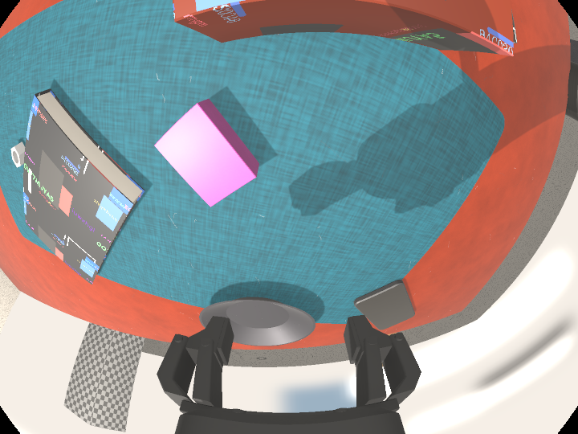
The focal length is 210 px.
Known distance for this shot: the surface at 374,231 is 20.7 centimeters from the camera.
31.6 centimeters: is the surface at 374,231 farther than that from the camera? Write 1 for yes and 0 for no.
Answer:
0
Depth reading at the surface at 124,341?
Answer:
It's 151.1 centimeters away.
